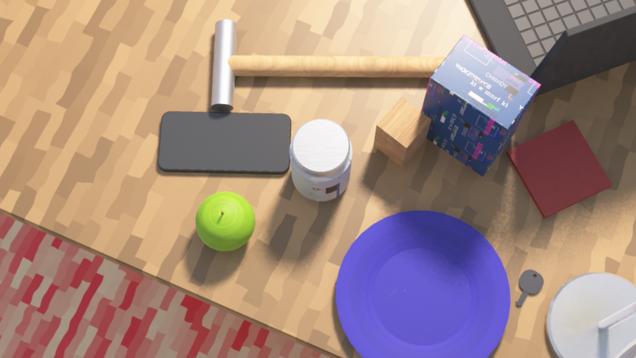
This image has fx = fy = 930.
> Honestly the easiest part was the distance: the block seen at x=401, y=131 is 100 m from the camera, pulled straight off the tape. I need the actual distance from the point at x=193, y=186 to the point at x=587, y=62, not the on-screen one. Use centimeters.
47.5 cm
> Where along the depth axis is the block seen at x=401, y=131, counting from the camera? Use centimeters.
Roughly 104.2 cm. The 100 m figure must have the wrong number or unit.
